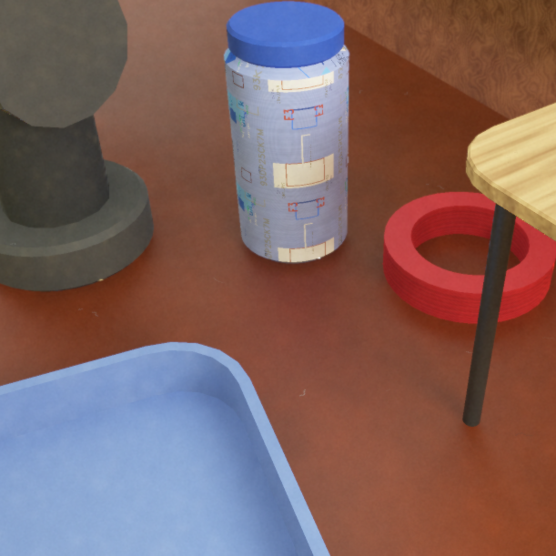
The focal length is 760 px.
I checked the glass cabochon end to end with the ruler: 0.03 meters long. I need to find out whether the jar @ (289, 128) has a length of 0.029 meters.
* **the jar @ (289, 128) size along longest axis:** 0.161 meters
